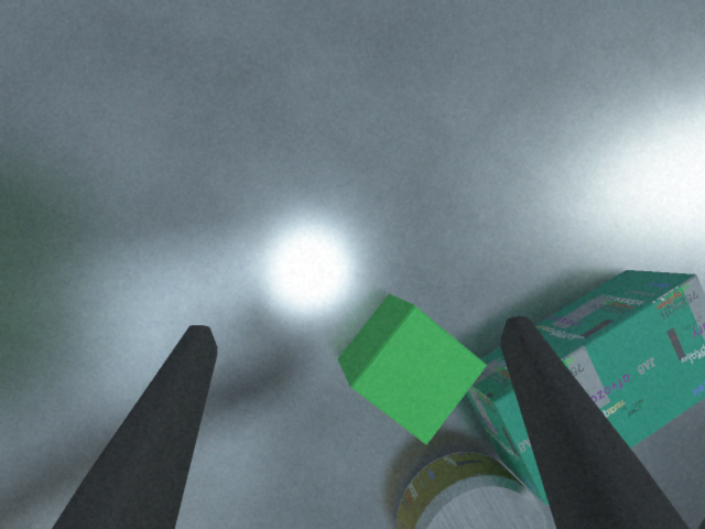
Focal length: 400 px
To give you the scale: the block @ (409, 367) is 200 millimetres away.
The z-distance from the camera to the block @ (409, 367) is 200 millimetres.
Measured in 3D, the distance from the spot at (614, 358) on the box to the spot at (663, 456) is 135 millimetres.
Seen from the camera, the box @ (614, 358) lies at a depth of 221 millimetres.
